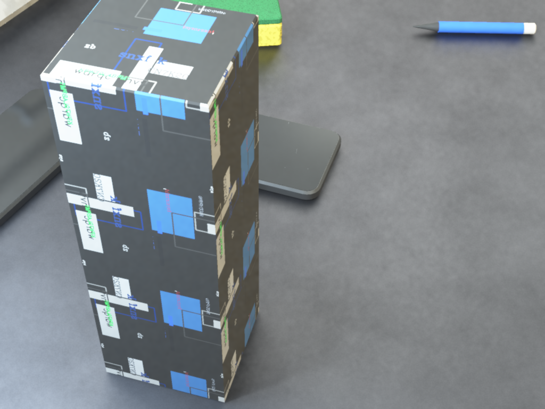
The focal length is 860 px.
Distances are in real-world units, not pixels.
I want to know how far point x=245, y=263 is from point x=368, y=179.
17.7 centimetres
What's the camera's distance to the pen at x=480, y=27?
71.9 centimetres
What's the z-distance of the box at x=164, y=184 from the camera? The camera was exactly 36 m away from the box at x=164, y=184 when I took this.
Roughly 36.1 centimetres. The 36 m figure must have the wrong number or unit.
